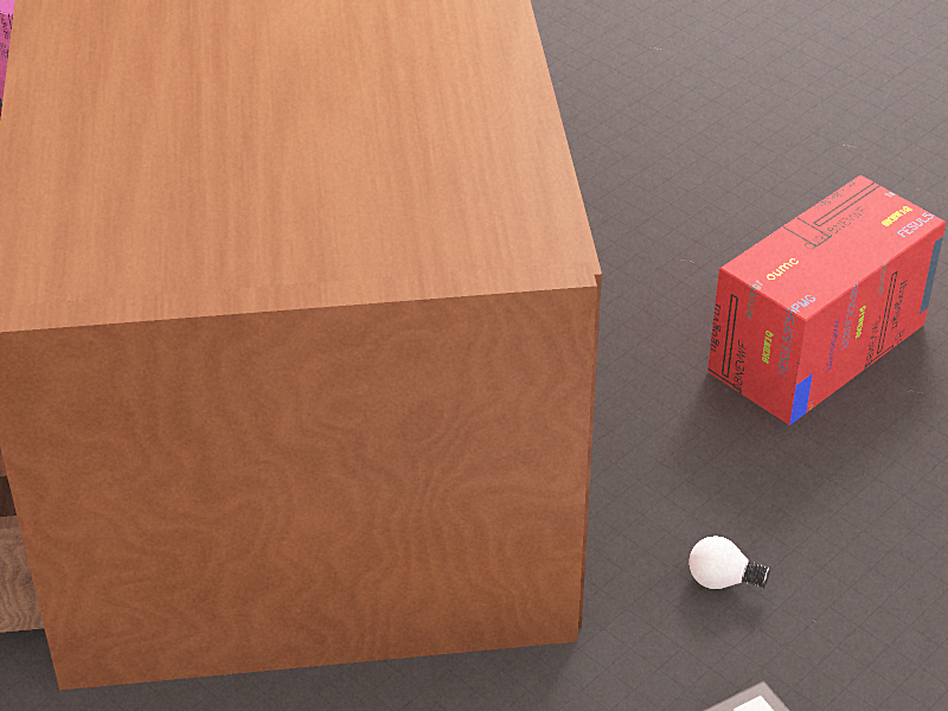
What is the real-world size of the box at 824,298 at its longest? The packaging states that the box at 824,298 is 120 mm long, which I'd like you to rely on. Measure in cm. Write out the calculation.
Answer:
Physical size = 12.0 cm (your figure)
No estimate is needed, so the answer is 12.0 cm.
